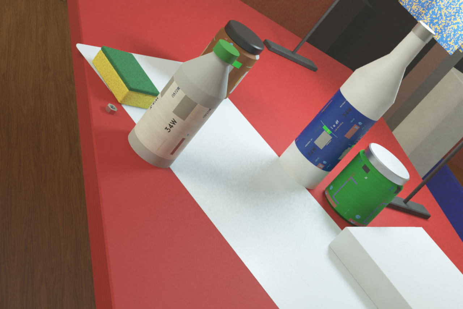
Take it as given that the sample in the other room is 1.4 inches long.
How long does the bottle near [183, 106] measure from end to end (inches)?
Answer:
7 inches
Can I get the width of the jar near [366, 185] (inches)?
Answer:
3 inches
